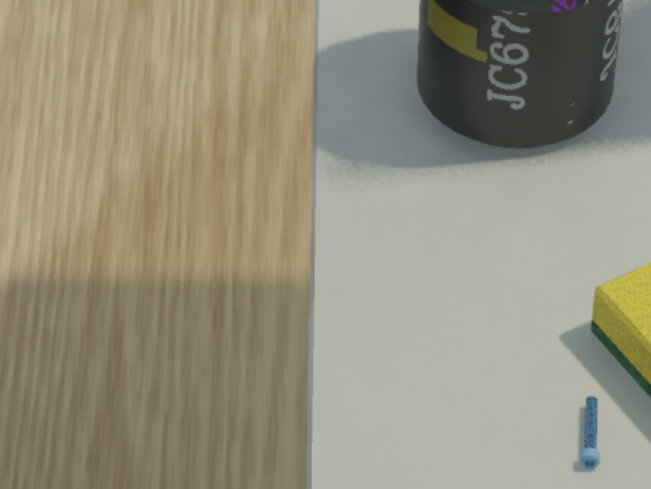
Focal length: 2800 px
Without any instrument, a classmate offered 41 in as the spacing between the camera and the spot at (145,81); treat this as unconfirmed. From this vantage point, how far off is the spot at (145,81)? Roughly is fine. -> 91 in
